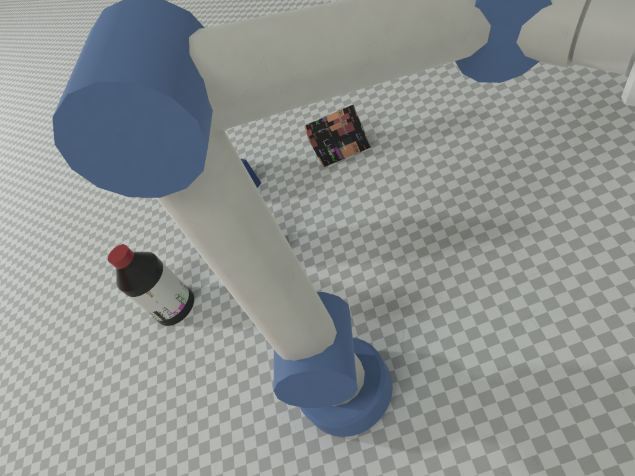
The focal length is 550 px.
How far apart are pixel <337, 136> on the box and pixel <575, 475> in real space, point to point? That's roughly 20.9 inches.
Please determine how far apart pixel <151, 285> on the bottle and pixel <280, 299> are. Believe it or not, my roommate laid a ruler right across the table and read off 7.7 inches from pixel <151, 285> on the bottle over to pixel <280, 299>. Using the given value, 7.7 inches.
